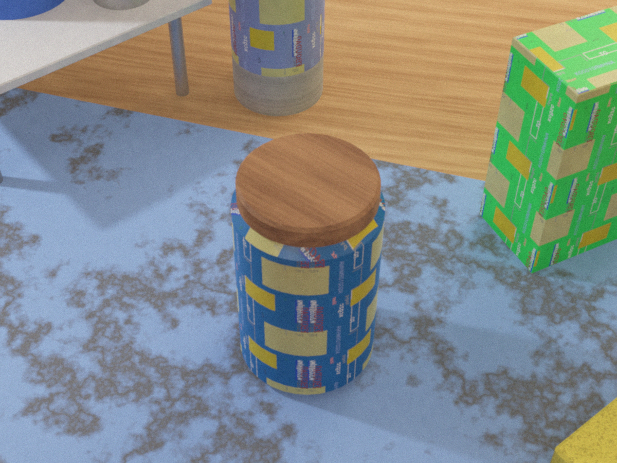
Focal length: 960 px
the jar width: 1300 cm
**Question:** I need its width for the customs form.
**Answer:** That 1300 cm doesn't fit this picture. I'd estimate 8.3 cm.

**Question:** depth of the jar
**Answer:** roughly 50.7 cm

